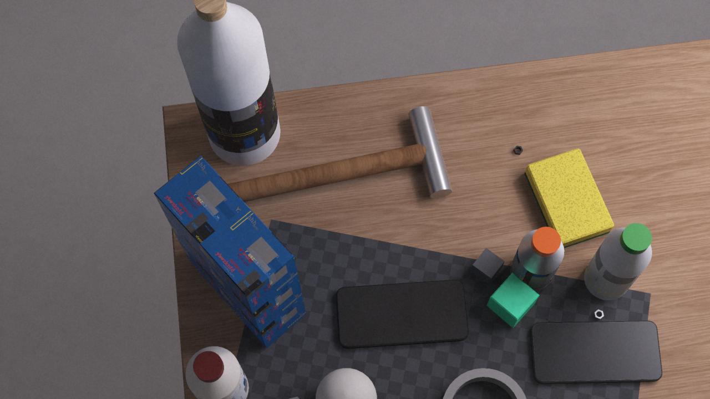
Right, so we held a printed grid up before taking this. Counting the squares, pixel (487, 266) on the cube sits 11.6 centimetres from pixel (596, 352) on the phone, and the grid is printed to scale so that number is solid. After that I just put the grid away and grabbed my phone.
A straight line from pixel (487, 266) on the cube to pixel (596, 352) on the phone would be 11.6 centimetres long.
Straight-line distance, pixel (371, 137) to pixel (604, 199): 21.7 centimetres.
